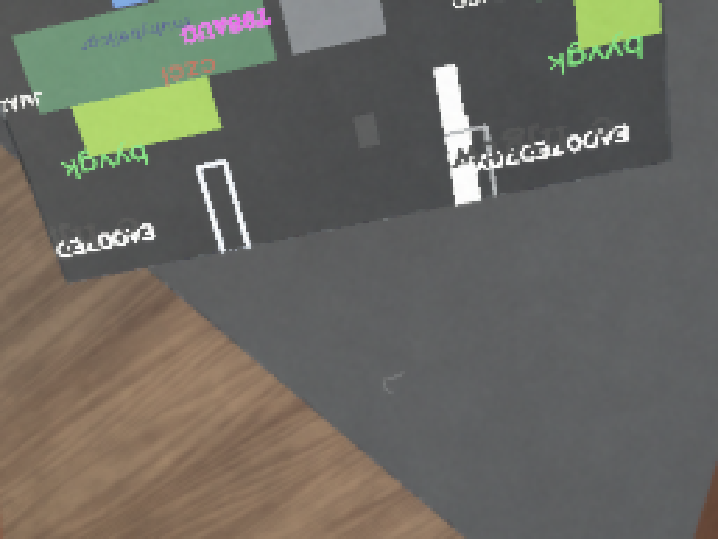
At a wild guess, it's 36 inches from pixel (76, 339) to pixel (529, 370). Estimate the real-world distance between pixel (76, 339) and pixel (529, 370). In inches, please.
Straight line: 40.1 inches.
